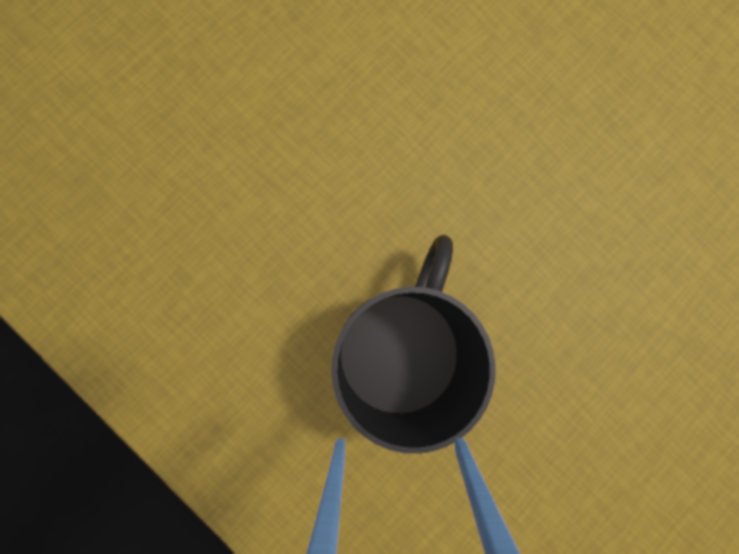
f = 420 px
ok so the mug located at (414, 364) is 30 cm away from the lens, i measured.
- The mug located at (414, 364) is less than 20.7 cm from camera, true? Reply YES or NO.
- NO
